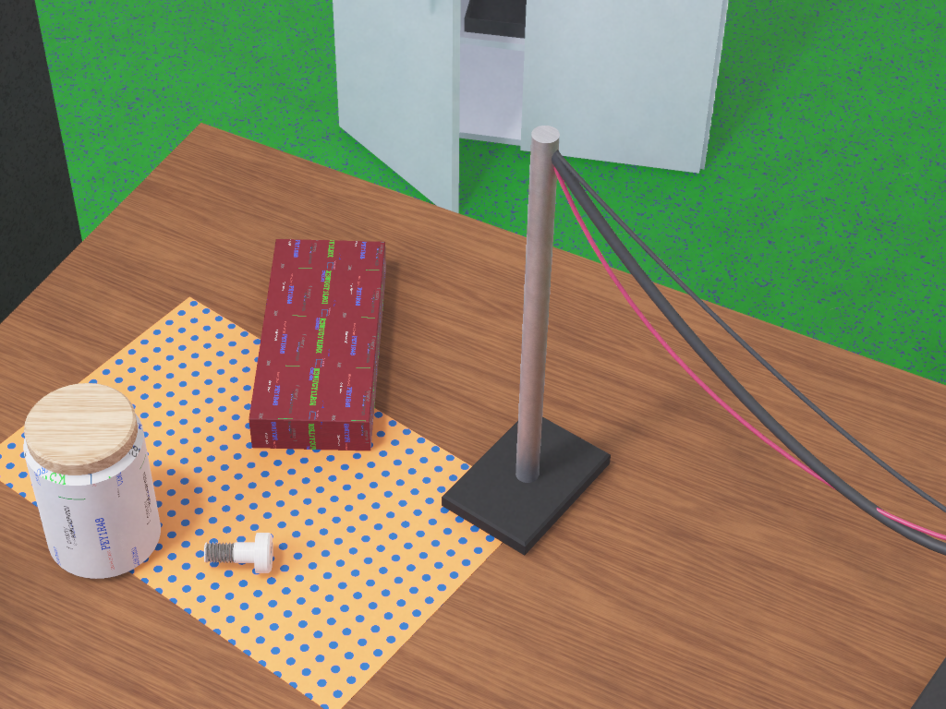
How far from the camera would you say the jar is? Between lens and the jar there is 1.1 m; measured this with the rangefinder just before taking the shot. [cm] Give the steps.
Depth ≈ 110.0 cm (your figure)
No estimate is needed, so the answer is 110.0 cm.
